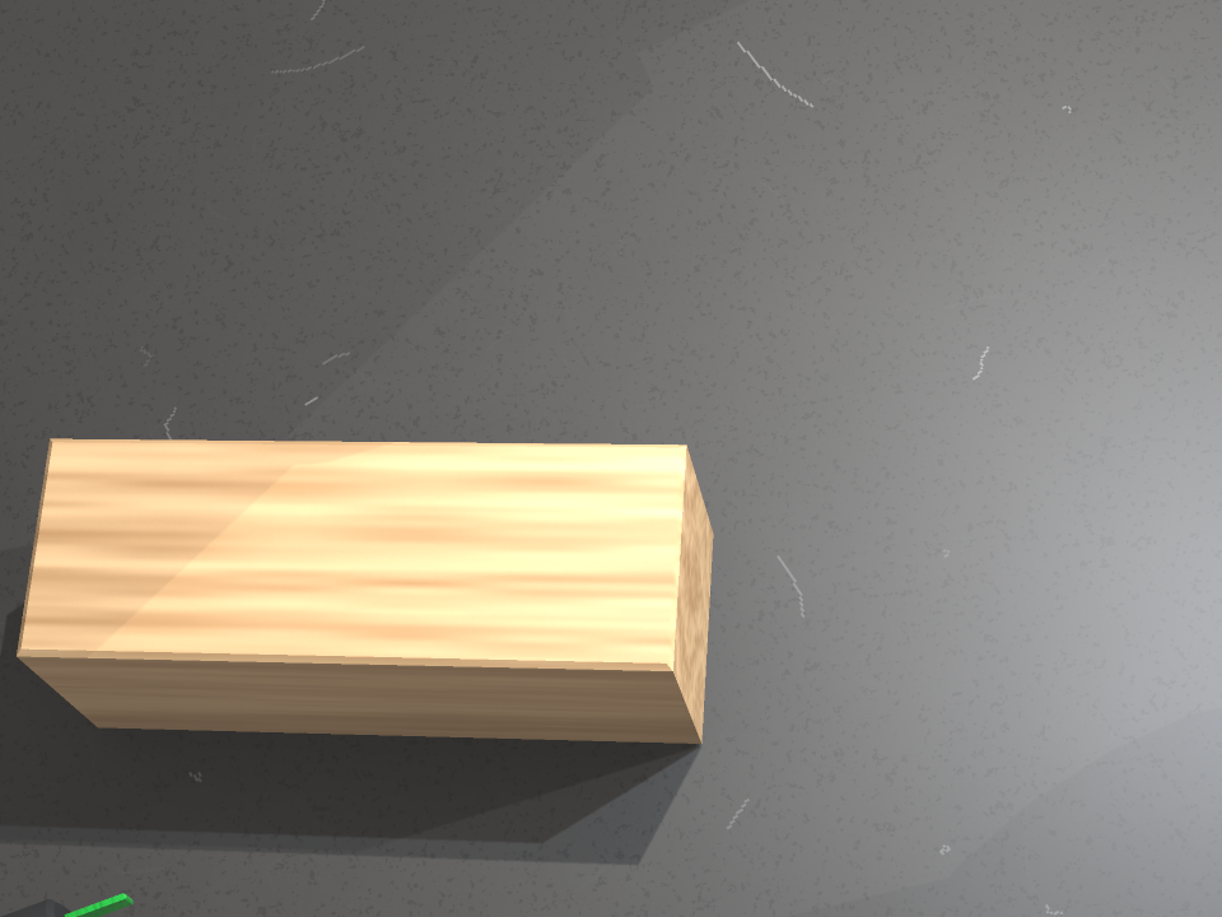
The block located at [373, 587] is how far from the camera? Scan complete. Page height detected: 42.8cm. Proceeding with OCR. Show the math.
Real size: about 16.4 cm
Opposite edges: (29, 576), (710, 594)
Size in pixels = sqrt((710 - 29)^2 + (594 - 576)^2) = 681 px
Focal length: about 2660 px
Depth = focal length * real size / size in pixels = 2660 * 16.4 / 681 = 64.1 cm
